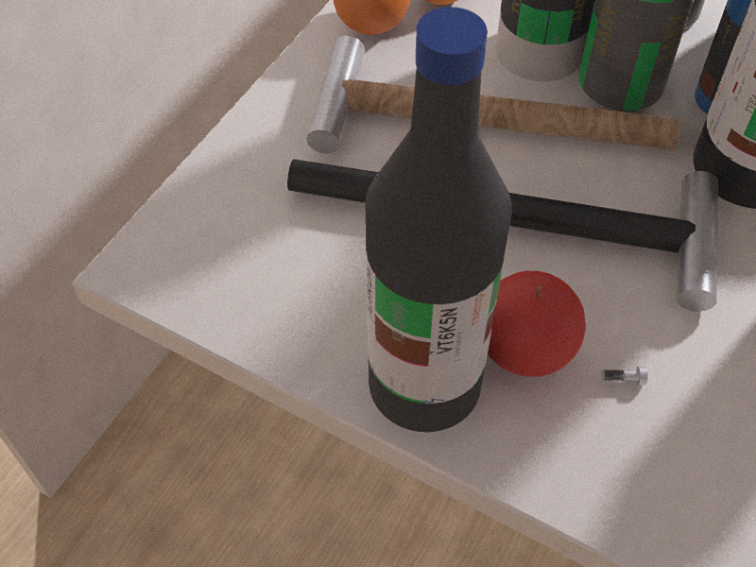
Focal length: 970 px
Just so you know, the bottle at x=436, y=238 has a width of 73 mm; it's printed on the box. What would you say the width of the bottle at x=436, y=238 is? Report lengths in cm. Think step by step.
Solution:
True size = 7.3 cm (as stated)
Answer: 7.3 cm
